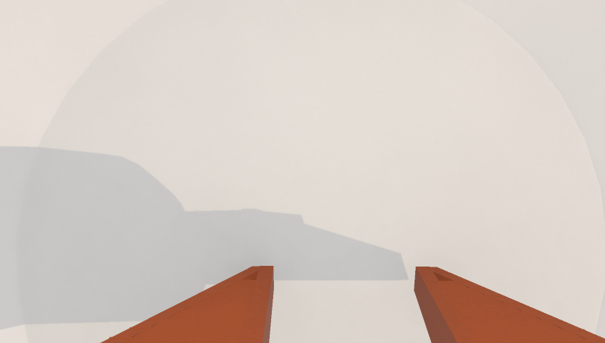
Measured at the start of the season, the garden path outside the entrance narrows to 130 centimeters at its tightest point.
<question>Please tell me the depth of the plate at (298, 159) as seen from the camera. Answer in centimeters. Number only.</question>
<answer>12.4</answer>
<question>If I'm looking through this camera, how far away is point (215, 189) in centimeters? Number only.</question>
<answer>12.3</answer>
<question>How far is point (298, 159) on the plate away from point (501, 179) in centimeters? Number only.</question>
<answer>5</answer>
